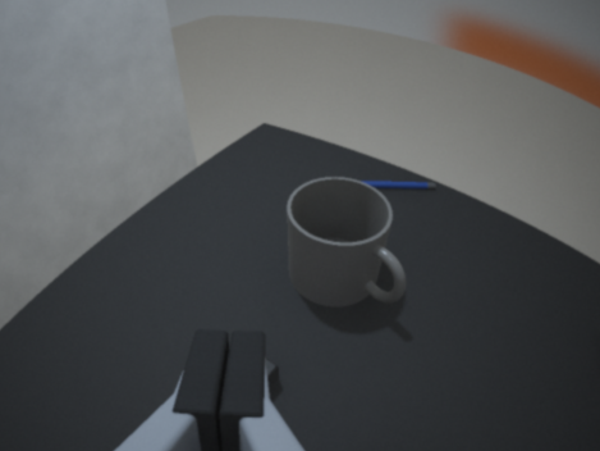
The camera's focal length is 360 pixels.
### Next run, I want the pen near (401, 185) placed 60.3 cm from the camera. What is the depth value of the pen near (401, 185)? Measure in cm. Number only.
47.1

